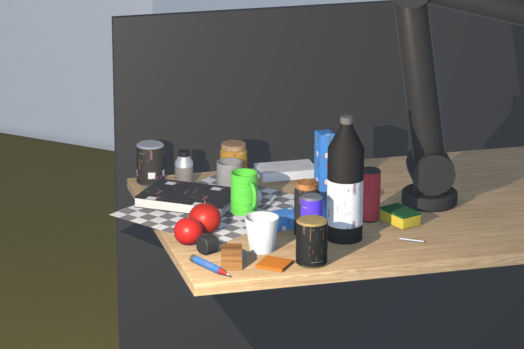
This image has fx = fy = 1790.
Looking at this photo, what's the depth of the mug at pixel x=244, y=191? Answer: Estimated at 452 cm.
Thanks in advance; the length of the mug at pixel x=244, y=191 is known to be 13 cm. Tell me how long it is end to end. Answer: It's 13 cm.
